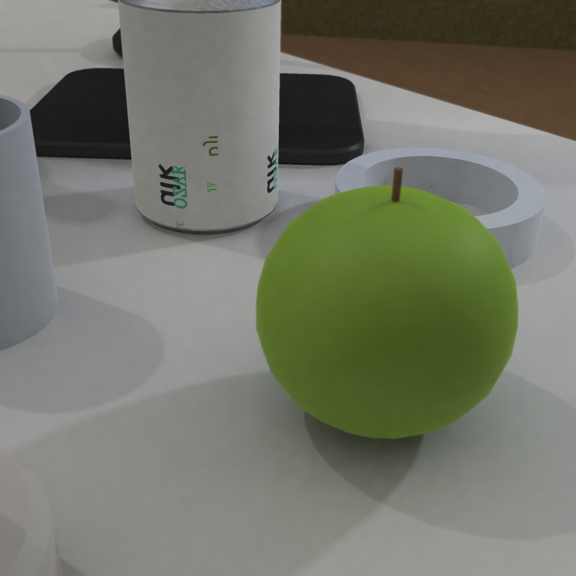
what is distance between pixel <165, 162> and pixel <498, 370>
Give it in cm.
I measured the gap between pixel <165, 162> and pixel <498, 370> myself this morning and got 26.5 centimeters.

Taking depth into account, pixel <165, 162> and pixel <498, 370> are 26.5 centimeters apart.

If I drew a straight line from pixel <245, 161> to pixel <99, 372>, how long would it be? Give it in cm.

The straight-line distance between pixel <245, 161> and pixel <99, 372> is 17.8 centimeters.

